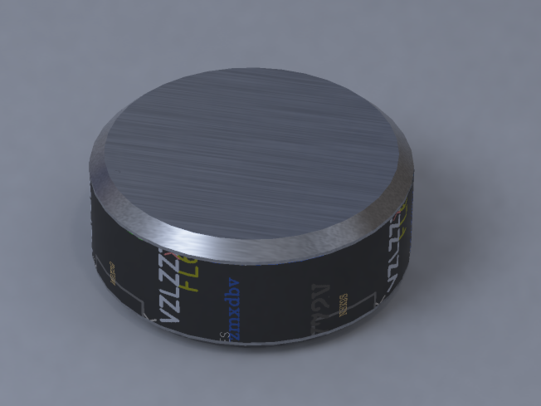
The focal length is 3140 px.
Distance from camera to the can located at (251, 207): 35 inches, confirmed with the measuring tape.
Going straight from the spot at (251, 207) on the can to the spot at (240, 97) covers 2 inches.
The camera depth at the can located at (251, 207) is 35 inches.
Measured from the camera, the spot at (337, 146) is 36 inches away.
